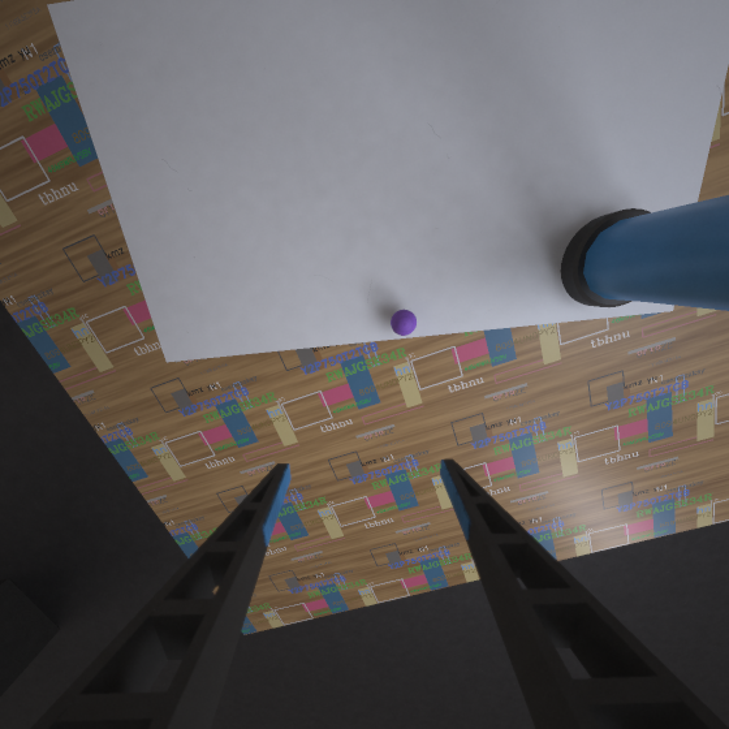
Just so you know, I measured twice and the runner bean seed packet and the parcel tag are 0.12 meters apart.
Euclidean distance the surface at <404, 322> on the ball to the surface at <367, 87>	0.21 meters
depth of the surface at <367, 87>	0.24 meters
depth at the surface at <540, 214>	0.27 meters
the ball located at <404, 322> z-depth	0.27 meters
